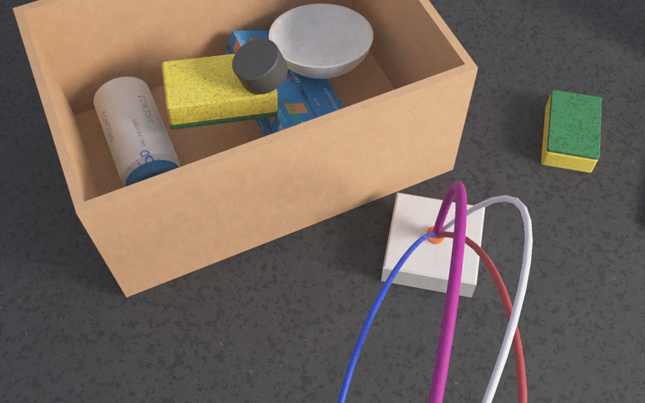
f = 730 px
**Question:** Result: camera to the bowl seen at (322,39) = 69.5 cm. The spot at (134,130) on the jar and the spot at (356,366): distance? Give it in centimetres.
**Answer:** 27 cm

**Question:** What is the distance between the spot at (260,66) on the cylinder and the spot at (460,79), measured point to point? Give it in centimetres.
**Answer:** 15.5 cm

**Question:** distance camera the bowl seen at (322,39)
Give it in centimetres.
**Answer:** 69.5 cm

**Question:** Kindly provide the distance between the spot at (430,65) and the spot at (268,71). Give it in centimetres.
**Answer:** 13.7 cm

